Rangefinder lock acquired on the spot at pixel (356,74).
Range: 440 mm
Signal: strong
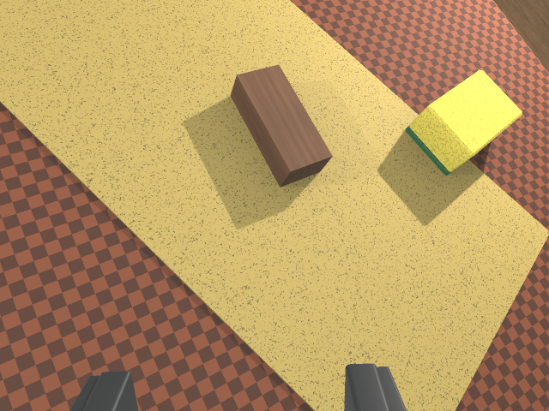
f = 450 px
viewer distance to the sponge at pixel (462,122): 396 mm
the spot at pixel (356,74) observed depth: 440 mm
